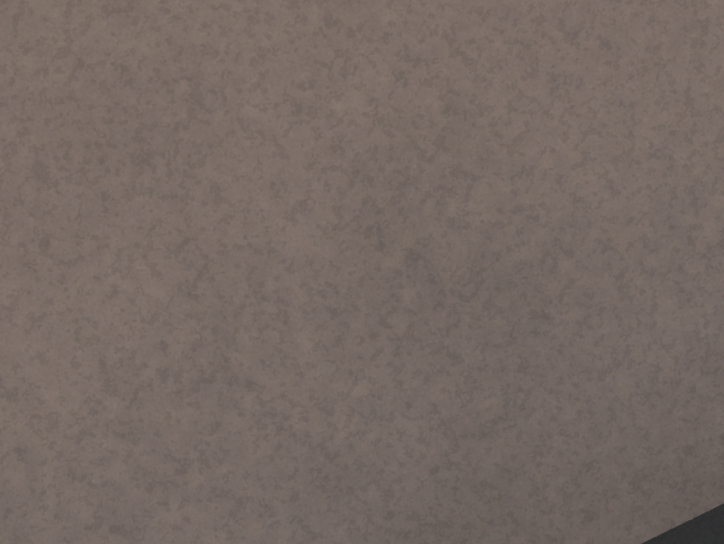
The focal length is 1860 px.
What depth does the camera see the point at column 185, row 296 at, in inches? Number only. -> 12.7
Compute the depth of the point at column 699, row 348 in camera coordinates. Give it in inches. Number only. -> 13.5
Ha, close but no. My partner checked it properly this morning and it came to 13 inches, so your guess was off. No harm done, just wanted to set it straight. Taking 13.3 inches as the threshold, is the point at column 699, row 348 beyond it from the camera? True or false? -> False.
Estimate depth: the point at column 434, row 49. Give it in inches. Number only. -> 12
